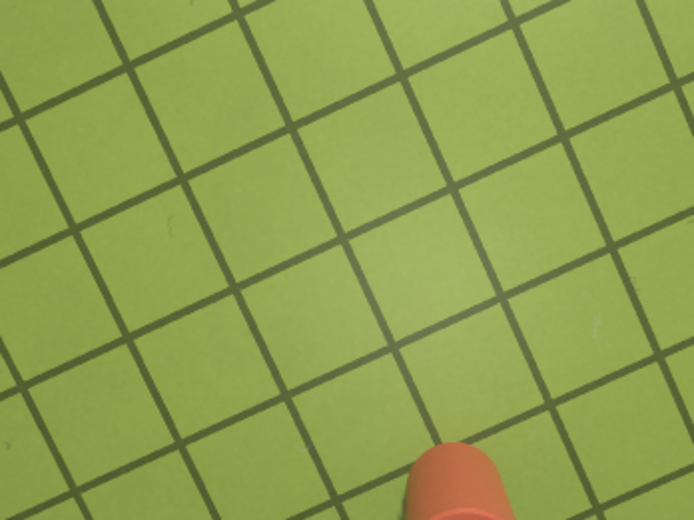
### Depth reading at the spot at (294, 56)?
About 196 mm

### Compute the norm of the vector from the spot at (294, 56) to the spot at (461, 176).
About 49 mm

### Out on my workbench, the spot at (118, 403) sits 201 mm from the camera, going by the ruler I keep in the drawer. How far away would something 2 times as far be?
402 mm

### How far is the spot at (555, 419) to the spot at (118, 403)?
About 108 mm

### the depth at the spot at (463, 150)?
About 193 mm

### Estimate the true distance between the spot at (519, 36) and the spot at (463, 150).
About 30 mm

